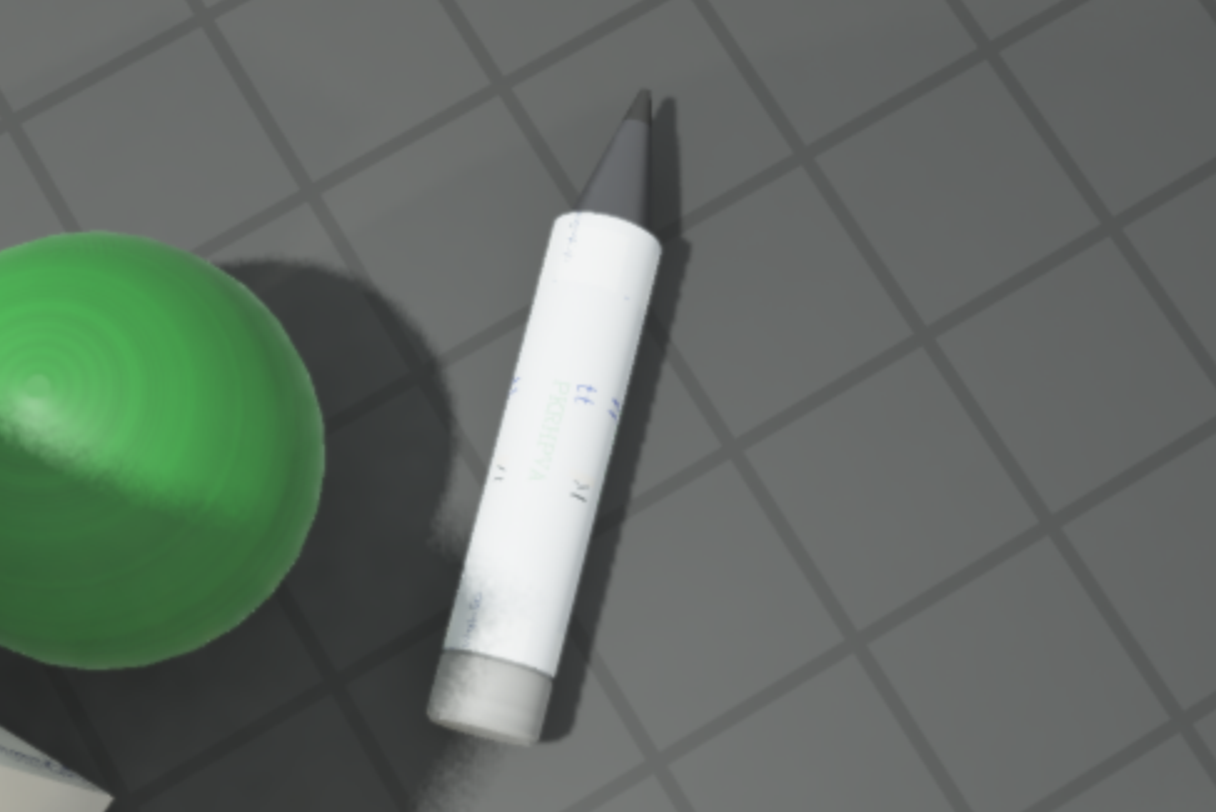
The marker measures 1.8 centimetres across.
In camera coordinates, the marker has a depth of 29.1 centimetres.
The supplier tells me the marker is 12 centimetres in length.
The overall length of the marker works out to 12 centimetres.
